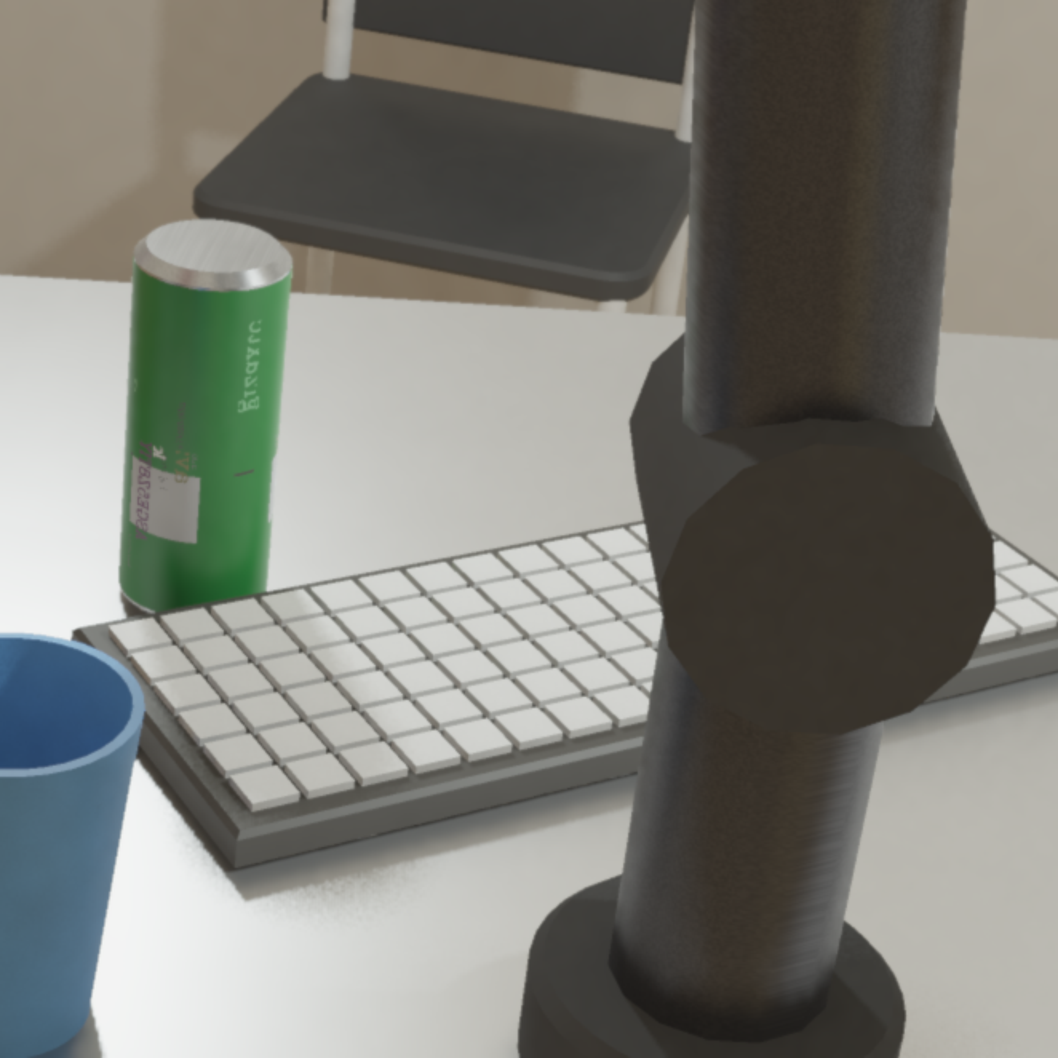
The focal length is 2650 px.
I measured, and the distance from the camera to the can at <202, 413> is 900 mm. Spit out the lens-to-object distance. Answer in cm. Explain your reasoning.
Depth = 90.0 cm (as stated)
No estimate is needed, so the answer is 90.0 cm.
